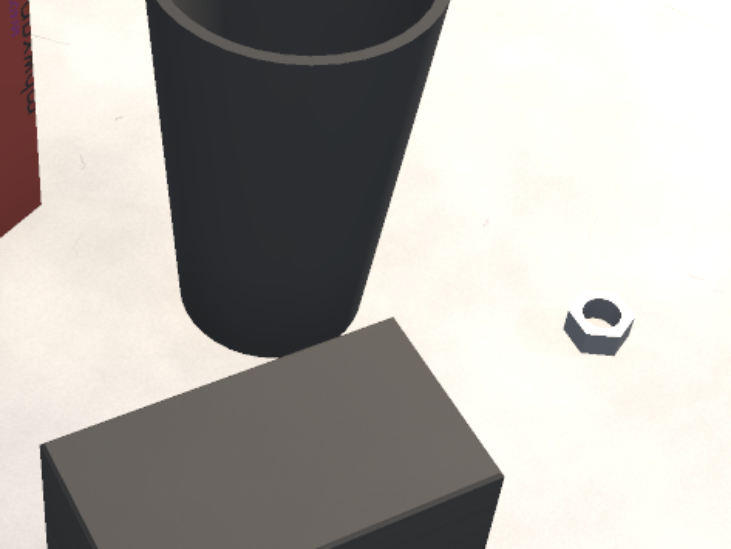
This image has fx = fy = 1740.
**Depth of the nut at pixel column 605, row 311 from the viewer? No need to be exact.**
0.48 m

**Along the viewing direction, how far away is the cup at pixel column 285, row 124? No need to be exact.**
0.39 m

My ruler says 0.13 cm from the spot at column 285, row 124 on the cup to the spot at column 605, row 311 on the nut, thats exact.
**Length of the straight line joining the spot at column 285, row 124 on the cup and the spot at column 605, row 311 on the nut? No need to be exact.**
0.13 cm can't be right. It looks like about 0.13 m.

